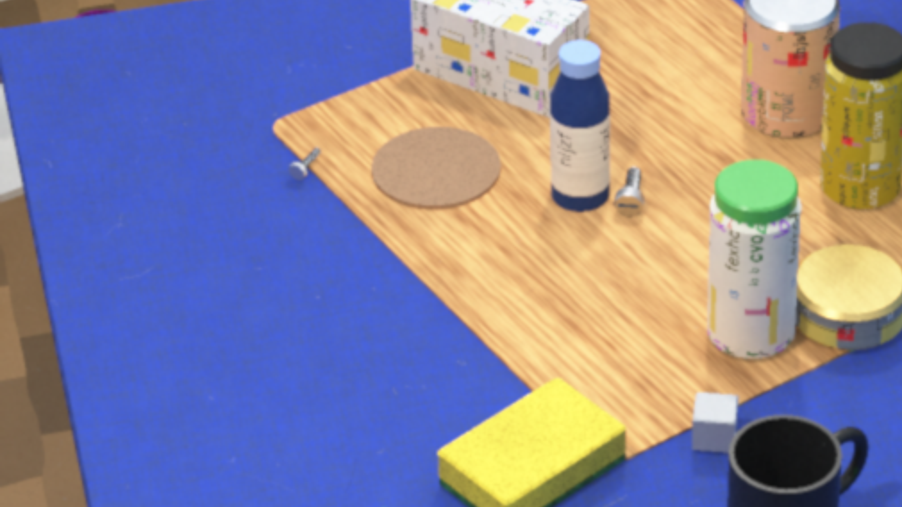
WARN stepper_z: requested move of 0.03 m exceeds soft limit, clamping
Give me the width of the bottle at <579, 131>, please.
0.04 m

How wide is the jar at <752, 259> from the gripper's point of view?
0.06 m

